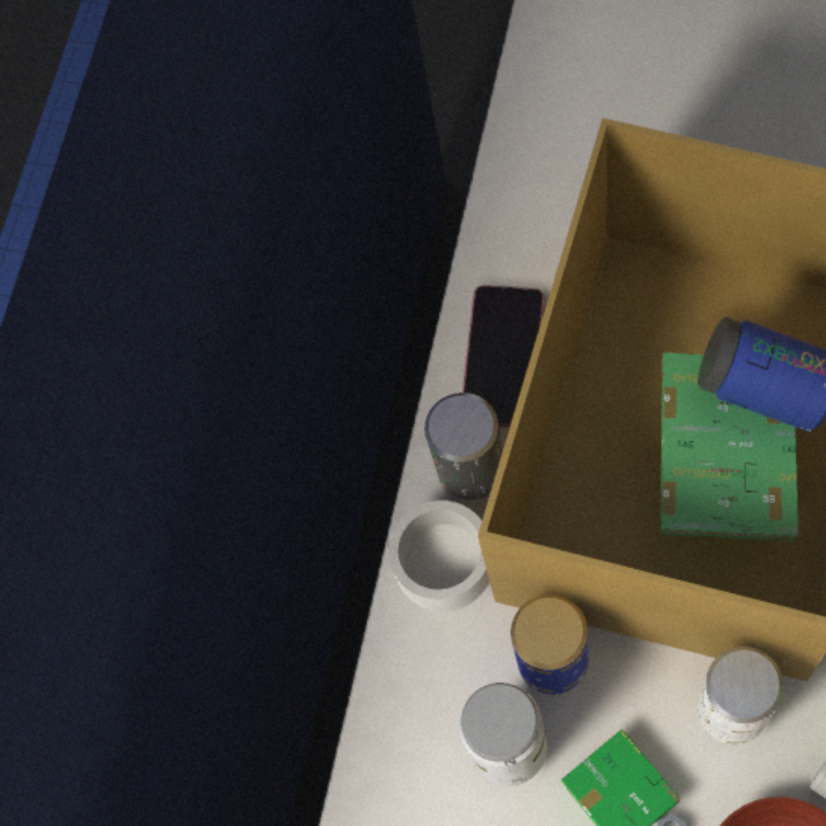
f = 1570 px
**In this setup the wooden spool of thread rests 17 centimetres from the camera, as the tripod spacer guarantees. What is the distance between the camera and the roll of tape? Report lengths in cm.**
147 centimetres

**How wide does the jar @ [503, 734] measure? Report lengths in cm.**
6 centimetres

